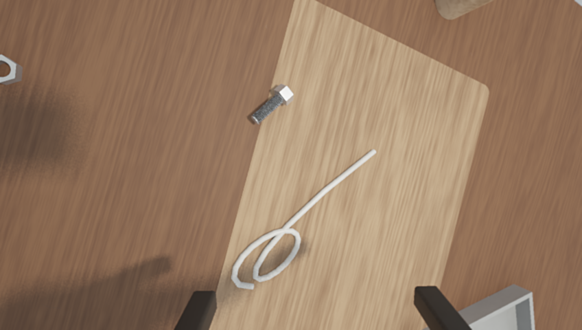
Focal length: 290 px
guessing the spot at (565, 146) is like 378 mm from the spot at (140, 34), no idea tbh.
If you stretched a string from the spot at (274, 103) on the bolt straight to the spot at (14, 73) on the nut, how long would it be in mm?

144 mm

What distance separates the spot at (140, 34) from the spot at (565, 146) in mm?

429 mm

